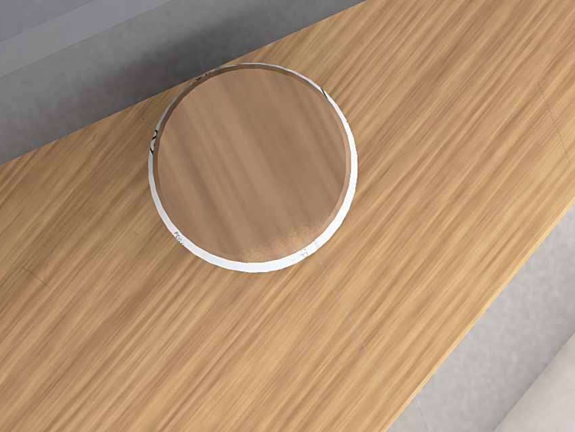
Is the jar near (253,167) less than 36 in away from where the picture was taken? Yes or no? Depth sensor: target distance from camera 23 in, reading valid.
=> yes
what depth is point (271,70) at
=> 23.1 in
